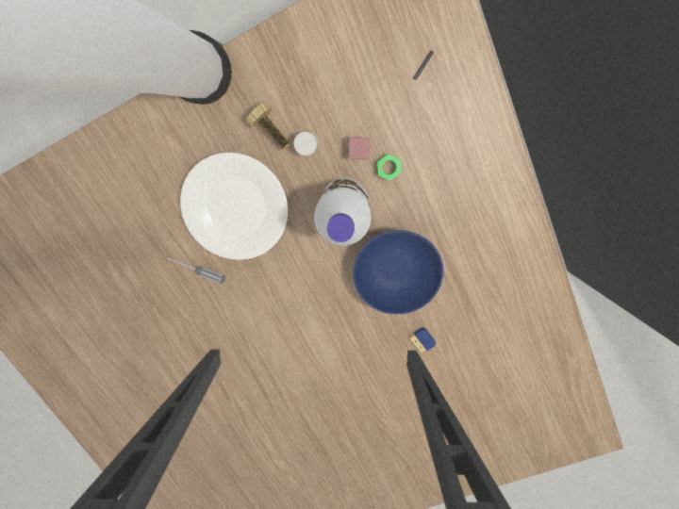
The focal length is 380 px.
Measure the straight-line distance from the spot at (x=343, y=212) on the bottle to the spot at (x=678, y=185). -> Roughly 24.1 inches
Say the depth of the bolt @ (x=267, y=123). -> Roughly 20.7 inches
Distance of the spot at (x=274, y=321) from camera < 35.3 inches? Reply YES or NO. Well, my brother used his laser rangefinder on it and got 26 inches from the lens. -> YES
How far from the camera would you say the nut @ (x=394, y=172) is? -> Roughly 22 inches
